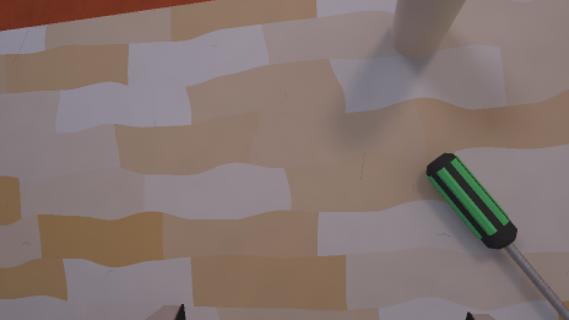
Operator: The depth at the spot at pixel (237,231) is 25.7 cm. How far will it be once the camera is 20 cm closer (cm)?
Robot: 5.7 cm.
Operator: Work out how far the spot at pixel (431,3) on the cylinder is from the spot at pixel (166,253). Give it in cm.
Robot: Approximately 22.6 cm.
